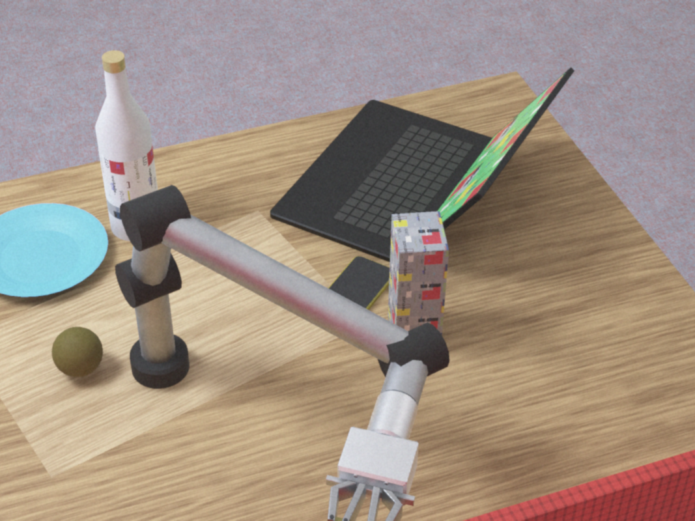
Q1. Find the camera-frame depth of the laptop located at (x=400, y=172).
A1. Approximately 2.02 metres.

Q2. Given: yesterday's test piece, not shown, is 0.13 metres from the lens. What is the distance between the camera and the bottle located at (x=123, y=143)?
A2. The camera is 1.79 metres from the bottle located at (x=123, y=143).

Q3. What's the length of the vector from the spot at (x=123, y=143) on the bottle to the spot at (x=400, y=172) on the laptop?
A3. Roughly 0.45 metres in a straight line.

